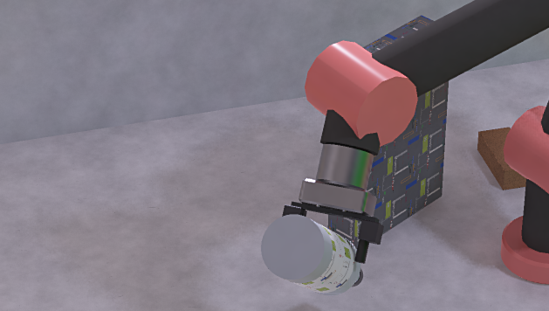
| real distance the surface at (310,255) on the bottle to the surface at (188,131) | 0.74 m |
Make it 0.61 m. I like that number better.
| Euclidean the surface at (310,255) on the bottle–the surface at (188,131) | 0.74 m |
